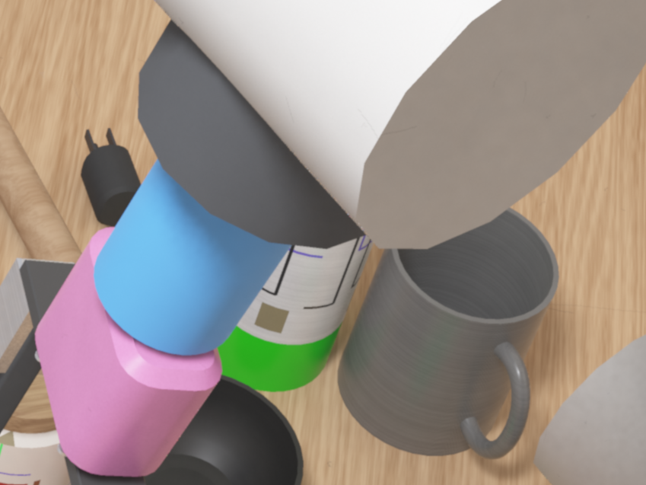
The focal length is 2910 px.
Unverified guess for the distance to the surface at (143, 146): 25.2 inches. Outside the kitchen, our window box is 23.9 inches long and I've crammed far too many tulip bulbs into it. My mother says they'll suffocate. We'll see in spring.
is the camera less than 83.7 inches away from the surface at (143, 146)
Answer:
Yes.
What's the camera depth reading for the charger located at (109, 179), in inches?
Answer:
About 62.8 inches.
